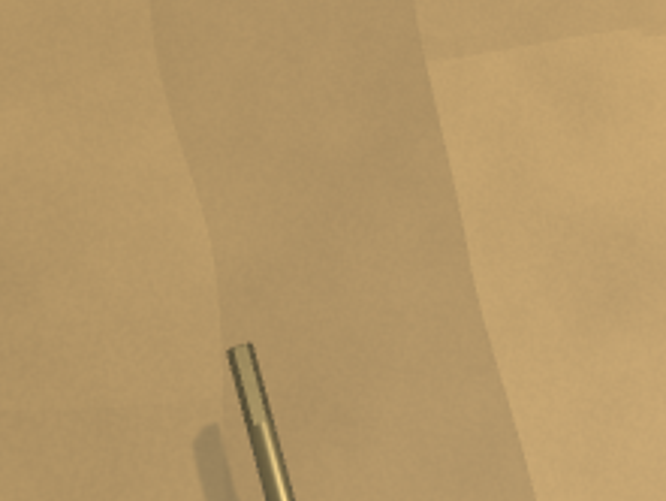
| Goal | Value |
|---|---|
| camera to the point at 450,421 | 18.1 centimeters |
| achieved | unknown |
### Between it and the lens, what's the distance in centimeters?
13.1 centimeters

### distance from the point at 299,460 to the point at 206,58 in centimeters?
6 centimeters

